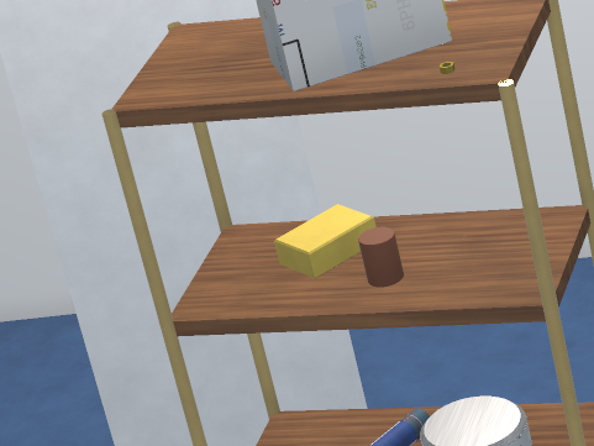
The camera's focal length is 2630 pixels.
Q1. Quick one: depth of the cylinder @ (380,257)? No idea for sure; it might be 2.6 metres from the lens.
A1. 1.98 metres.

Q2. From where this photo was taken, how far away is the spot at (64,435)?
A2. 4.31 metres.

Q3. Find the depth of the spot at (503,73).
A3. 1.85 metres.

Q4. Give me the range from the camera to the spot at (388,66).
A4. 1.9 metres.

